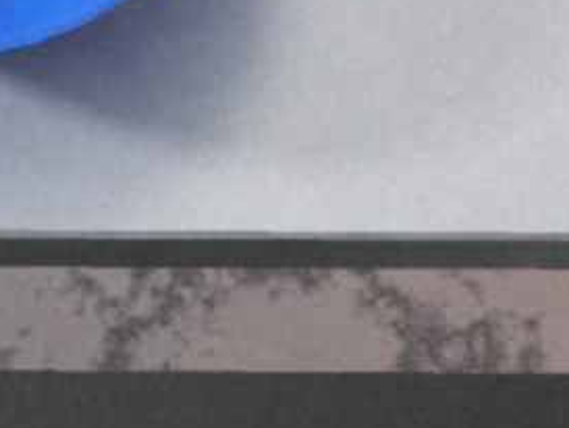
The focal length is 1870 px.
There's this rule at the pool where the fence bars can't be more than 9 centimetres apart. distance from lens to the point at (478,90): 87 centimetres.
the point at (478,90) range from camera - 87 centimetres.
